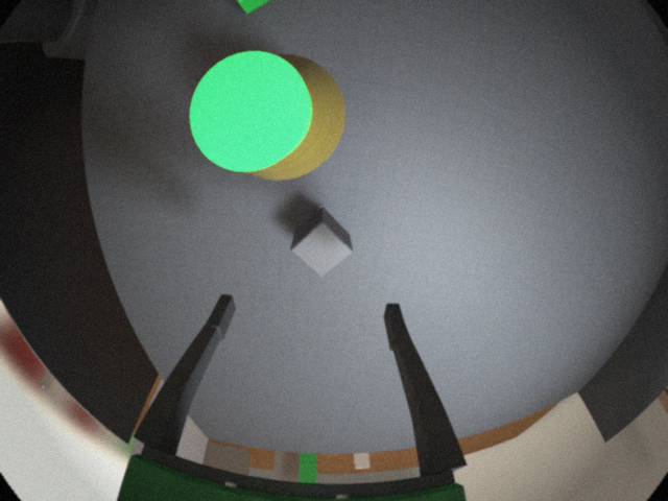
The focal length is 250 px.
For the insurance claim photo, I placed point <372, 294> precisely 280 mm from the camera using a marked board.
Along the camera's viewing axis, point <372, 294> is 280 mm out.
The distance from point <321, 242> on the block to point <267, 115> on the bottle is 150 mm.
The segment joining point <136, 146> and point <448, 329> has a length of 449 mm.
